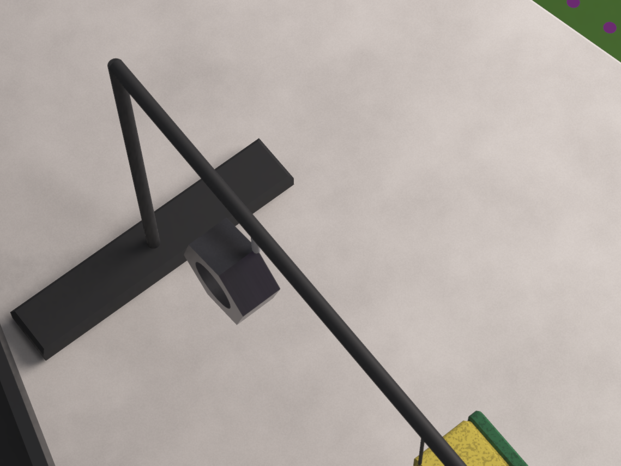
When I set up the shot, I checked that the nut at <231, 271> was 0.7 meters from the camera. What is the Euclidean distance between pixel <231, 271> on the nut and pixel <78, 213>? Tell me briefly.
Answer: Straight line: 0.196 meters.
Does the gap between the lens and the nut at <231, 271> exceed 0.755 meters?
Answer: no
